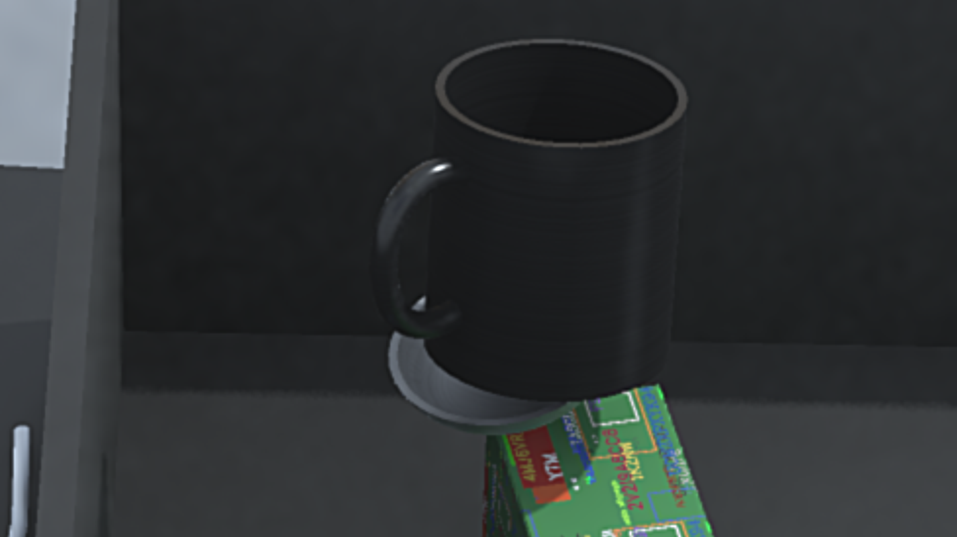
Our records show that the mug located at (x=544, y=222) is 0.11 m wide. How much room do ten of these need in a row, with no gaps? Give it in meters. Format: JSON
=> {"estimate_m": 1.1}
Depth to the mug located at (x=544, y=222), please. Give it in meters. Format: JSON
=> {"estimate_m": 1.93}
